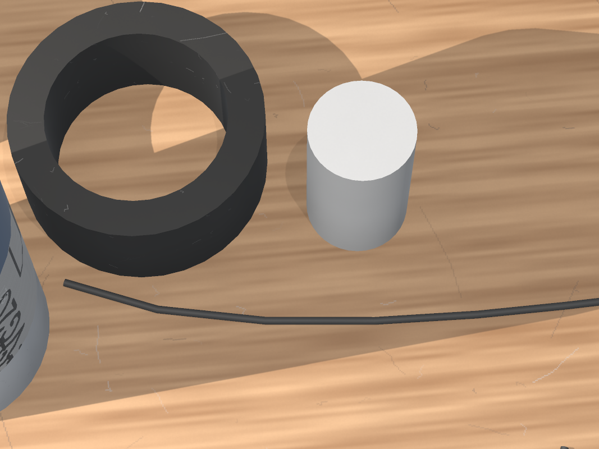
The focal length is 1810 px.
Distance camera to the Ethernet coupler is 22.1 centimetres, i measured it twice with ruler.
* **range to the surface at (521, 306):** 76.2 centimetres
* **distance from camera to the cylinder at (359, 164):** 70.6 centimetres
